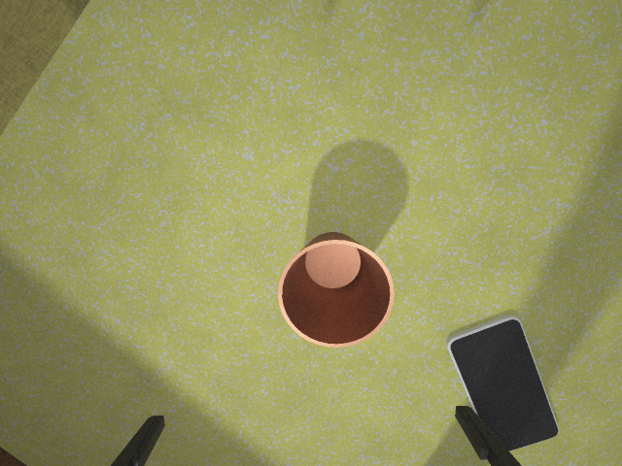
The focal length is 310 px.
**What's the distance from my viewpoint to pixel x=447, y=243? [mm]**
About 310 millimeters.

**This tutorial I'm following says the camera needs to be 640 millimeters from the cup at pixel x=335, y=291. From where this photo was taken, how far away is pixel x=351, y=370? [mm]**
347 millimeters from the camera.

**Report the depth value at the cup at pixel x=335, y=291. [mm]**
Roughly 315 millimeters from the viewpoint.

